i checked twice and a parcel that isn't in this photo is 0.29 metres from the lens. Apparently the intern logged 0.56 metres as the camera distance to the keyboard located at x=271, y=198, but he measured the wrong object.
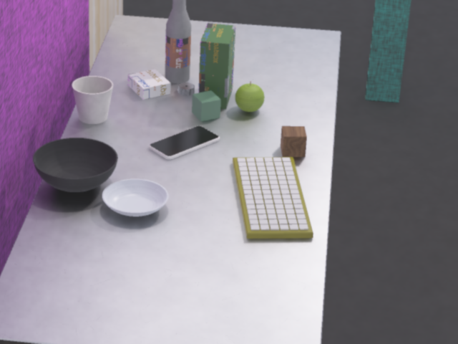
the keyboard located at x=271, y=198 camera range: 2.67 metres
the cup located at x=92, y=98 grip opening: 0.08 metres
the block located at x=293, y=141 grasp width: 0.06 metres
